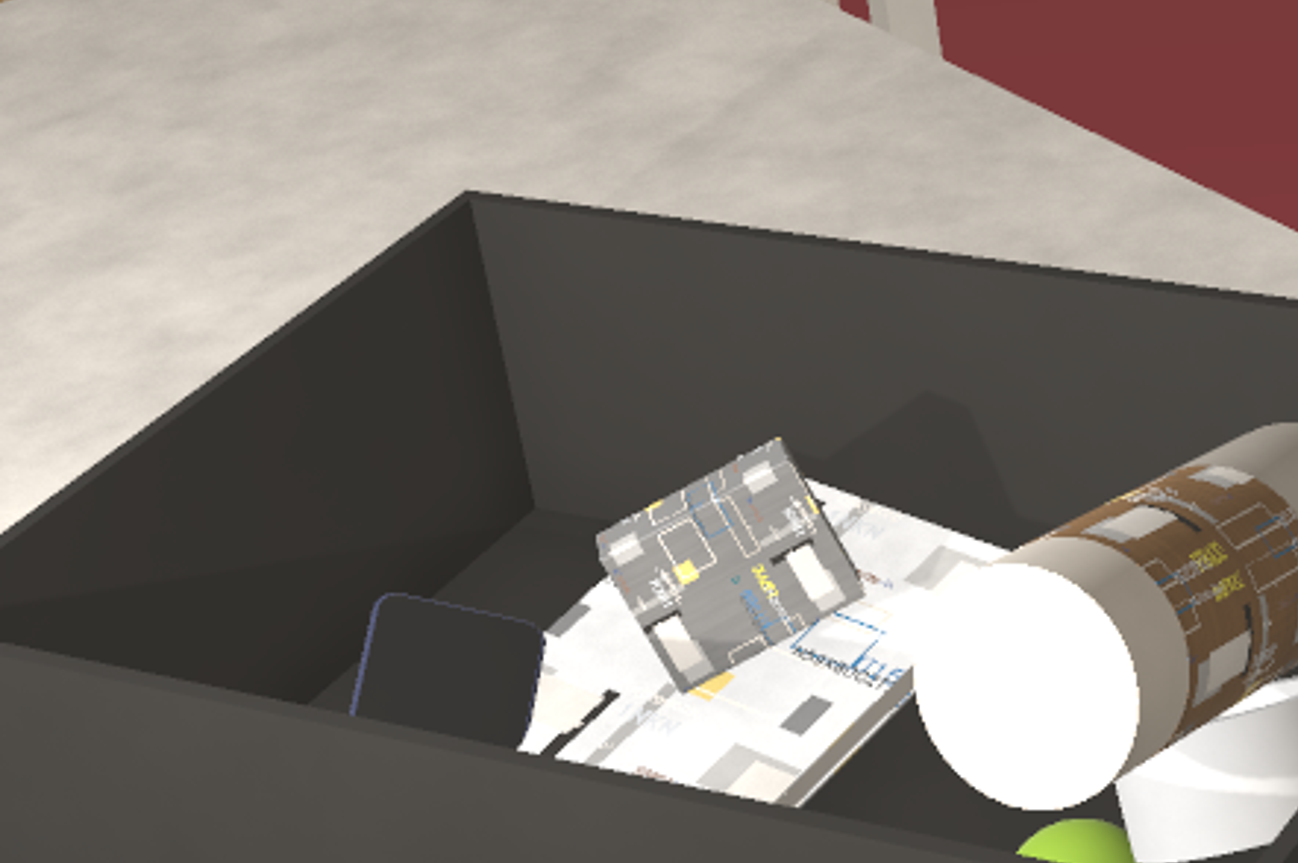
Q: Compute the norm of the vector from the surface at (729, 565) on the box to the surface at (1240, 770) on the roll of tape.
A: Looks like 0.29 meters.
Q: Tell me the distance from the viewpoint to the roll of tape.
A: Around 1.47 meters.
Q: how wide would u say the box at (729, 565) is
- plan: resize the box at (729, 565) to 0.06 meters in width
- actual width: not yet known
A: Maybe 0.09 meters.
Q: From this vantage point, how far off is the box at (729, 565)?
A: The camera is 1.67 meters from the box at (729, 565).
